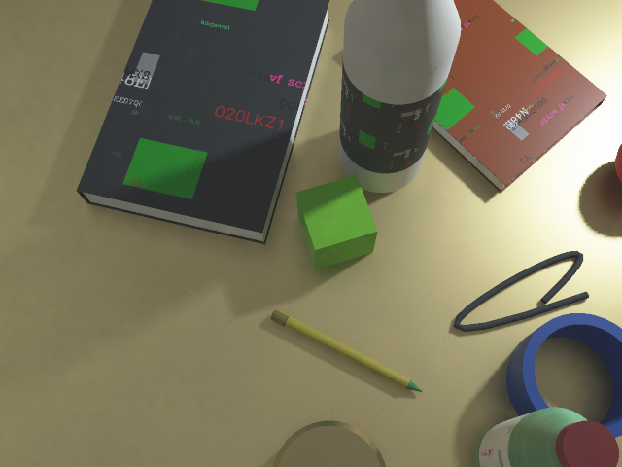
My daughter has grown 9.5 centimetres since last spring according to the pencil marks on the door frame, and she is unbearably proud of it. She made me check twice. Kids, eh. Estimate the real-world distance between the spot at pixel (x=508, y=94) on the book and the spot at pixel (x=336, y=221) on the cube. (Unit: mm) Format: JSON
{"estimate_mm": 212}

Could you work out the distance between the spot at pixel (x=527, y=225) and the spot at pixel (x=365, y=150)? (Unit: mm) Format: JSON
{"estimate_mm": 166}

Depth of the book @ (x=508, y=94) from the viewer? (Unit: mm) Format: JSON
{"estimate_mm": 615}

